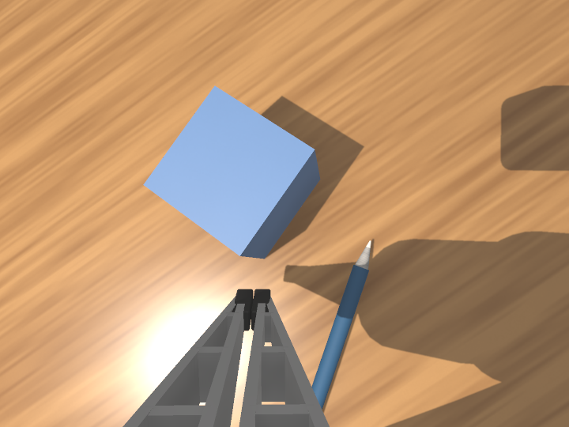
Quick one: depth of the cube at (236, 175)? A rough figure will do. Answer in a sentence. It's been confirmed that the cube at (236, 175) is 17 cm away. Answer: It's 17 cm away.
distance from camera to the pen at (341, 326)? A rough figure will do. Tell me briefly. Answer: 20 cm.
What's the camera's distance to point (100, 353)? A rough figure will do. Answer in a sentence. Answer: It's 23 cm away.
